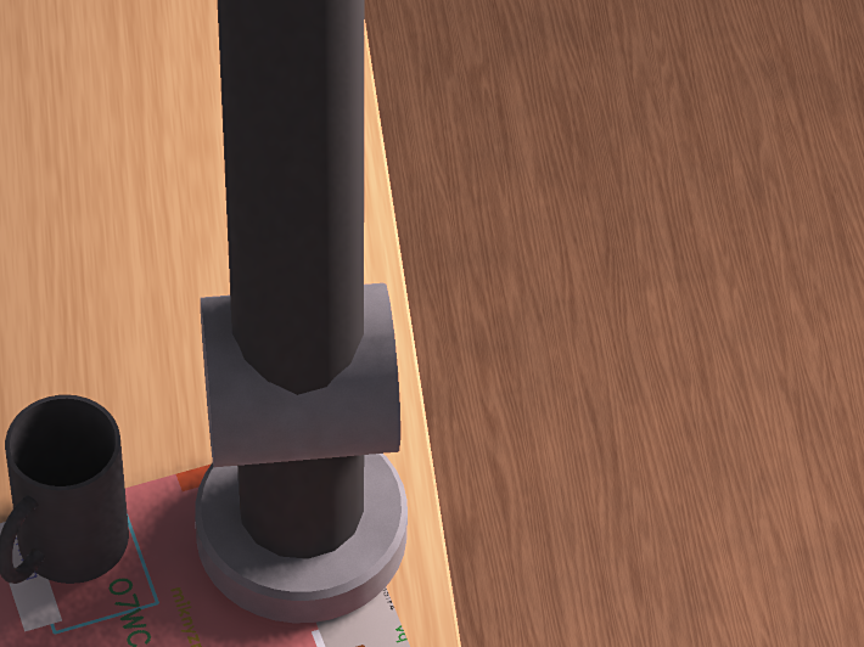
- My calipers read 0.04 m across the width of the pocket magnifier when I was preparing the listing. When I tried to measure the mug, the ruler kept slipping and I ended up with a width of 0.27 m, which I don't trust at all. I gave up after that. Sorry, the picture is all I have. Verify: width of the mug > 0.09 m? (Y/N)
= N.
